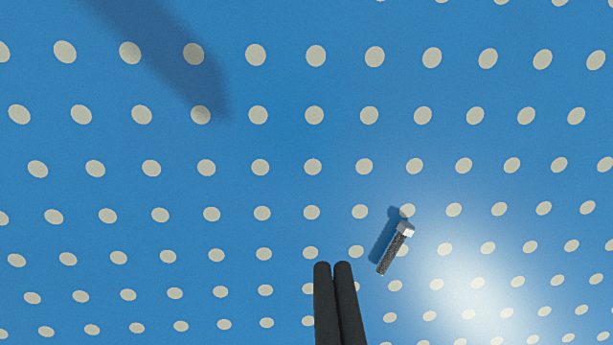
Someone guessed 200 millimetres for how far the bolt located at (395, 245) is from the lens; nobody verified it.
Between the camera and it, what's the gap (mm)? About 156 millimetres
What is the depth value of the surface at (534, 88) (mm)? About 135 millimetres
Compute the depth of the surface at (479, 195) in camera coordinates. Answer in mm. About 155 millimetres
